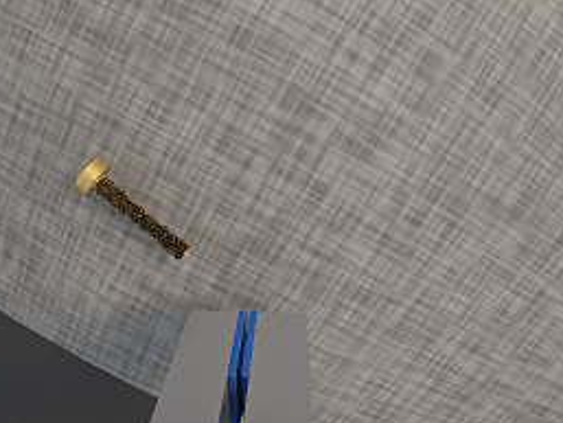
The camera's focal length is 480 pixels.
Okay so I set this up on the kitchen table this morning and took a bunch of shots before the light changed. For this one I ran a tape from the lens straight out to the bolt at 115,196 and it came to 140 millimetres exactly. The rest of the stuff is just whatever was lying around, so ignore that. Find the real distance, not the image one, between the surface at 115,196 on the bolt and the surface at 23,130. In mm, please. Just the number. 42
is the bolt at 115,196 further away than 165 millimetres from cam no
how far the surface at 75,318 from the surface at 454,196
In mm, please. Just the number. 142
